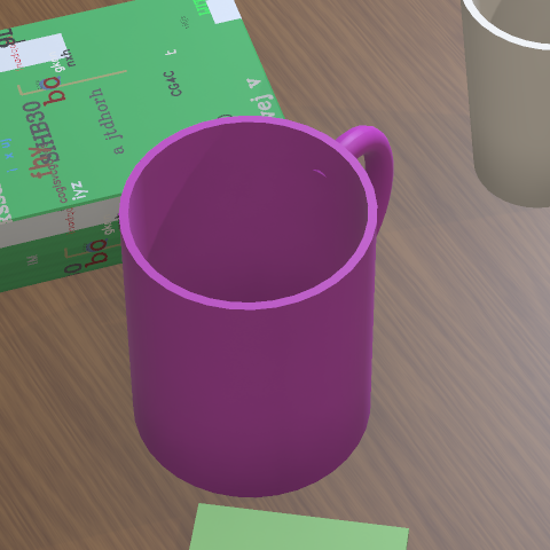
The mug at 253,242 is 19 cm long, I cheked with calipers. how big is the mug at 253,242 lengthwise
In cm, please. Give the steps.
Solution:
Real size ≈ 19.0 cm (from the question)
No estimate is needed, so the answer is 19.0 cm.
